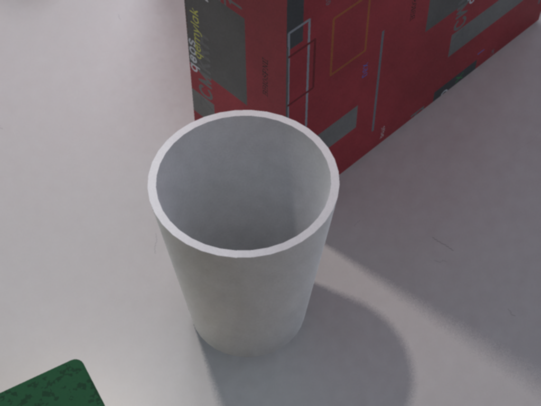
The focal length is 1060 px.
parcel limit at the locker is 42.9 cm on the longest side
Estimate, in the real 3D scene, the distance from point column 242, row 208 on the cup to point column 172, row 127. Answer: They're about 9.2 cm apart.
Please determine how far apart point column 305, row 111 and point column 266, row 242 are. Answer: My estimate is 5.8 cm.
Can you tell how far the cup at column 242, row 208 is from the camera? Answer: Its depth is about 43.3 cm.
